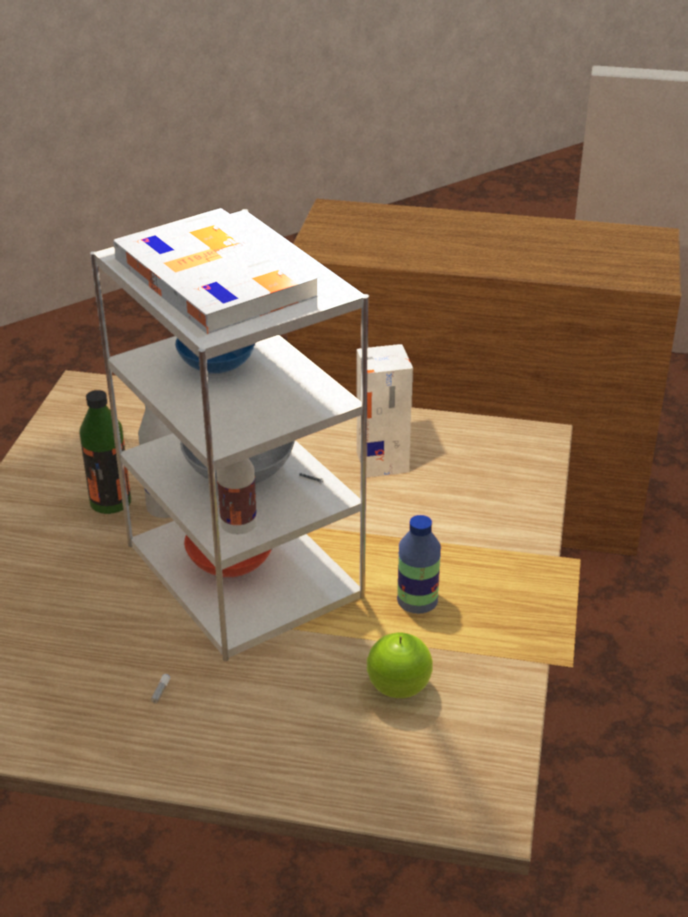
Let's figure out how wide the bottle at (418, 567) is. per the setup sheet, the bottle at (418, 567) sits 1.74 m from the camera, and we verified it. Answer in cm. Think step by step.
Distance ≈ 174.0 cm (given)
Endpoints: (398, 563), (439, 564)
Span in pixels = √((439 - 398)² + (564 - 563)²) = 41 px
Focal length ≈ 1290 px
True span = distance × span in pixels / focal length = 174.0 × 41 / 1290 = 5.5 cm
